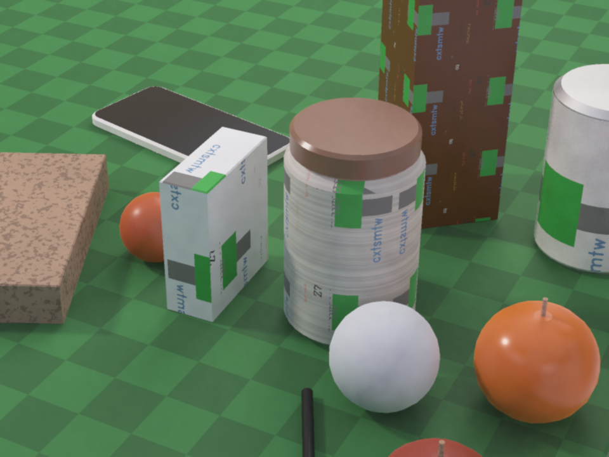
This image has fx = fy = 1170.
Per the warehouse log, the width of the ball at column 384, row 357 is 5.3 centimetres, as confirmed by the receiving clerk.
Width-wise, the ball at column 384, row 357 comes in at 5.3 centimetres.
